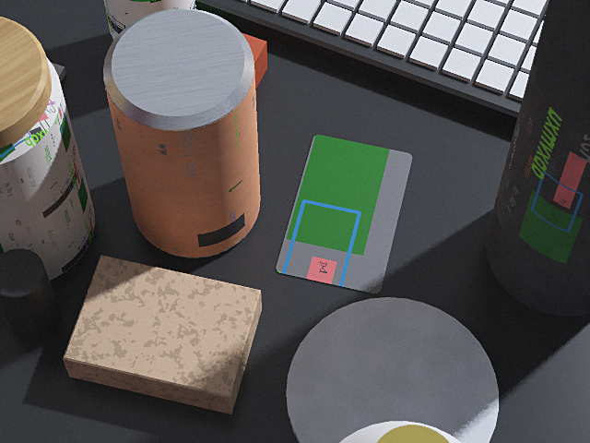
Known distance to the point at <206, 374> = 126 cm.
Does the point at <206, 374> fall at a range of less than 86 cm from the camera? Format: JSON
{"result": false}

